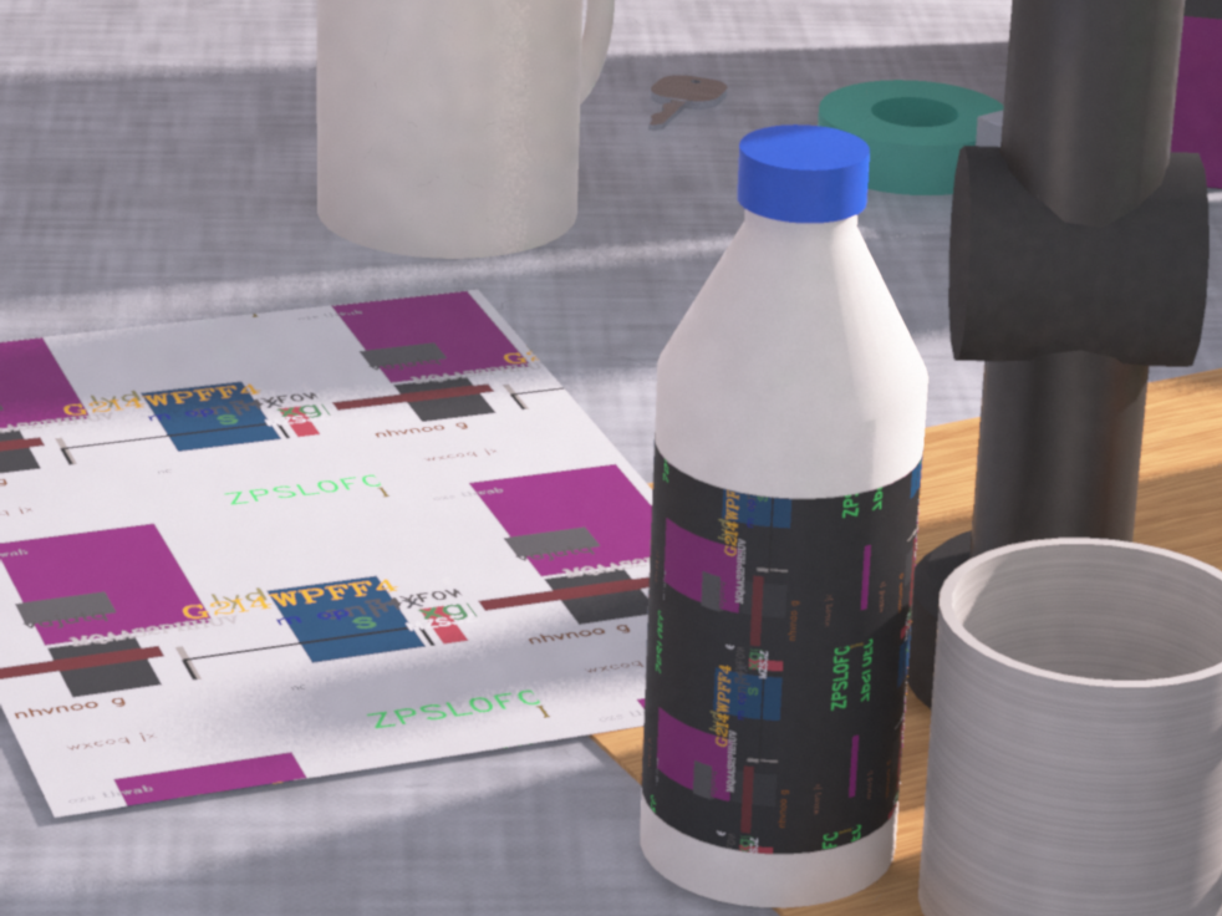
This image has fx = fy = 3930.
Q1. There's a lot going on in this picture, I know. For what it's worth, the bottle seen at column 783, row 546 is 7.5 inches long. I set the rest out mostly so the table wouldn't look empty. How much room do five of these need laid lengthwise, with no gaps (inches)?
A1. 37.5 inches

